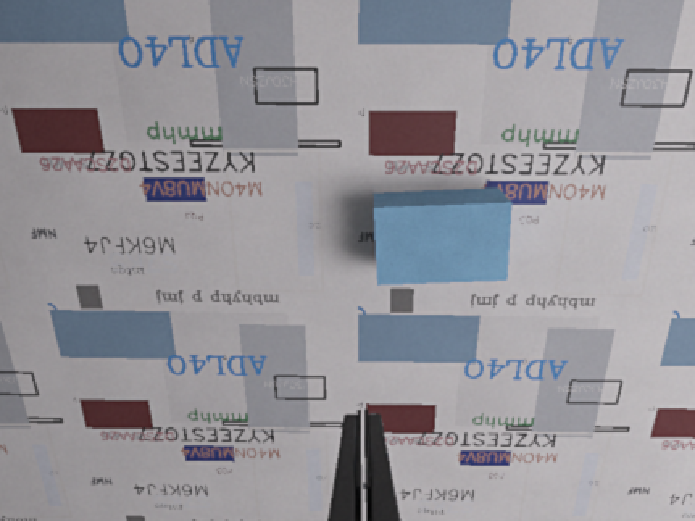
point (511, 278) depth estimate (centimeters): 23.3
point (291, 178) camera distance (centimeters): 21.7
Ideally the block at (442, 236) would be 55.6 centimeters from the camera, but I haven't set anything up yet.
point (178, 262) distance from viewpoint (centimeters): 23.7
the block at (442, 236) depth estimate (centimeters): 20.3
